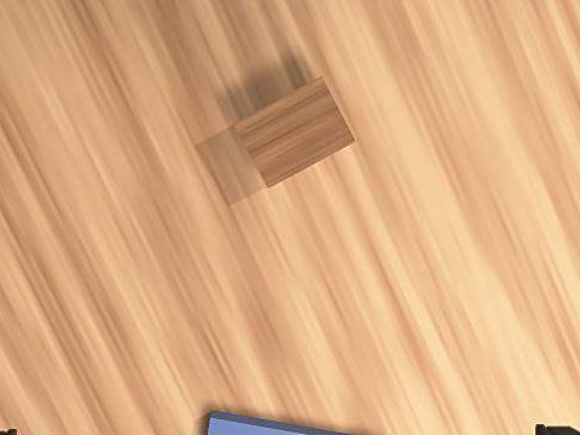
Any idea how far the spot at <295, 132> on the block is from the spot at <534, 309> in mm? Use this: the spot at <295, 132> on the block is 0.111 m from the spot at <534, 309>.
111 millimeters
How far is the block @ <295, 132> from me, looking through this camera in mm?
Approximately 211 millimeters
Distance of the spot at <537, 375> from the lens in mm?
Approximately 235 millimeters
